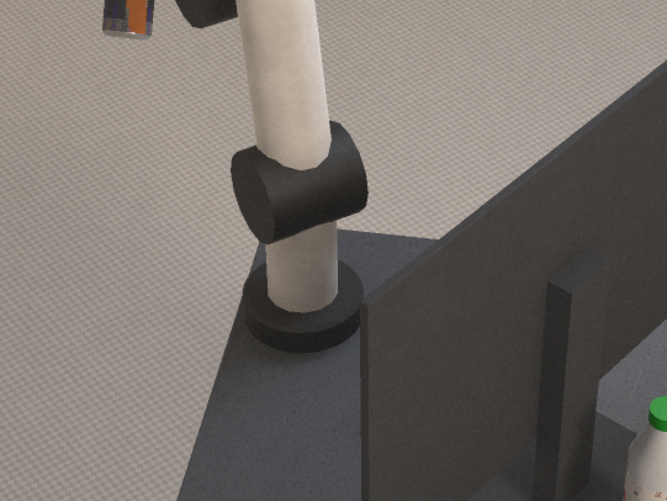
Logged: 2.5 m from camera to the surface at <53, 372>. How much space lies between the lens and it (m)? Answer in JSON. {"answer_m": 2.5}
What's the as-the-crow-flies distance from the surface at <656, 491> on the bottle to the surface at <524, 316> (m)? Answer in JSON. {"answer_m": 0.16}
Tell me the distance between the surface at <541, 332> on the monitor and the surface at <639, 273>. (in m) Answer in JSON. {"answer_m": 0.12}
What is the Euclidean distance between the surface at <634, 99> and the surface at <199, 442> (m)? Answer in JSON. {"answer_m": 0.44}
